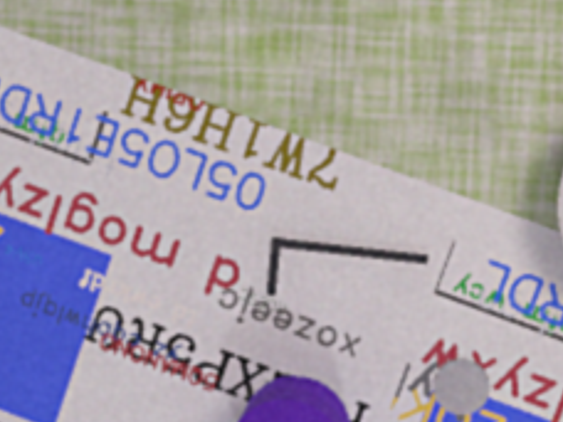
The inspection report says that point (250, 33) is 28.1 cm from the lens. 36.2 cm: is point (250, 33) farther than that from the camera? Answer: No.
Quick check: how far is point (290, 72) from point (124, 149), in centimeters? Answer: 5.9
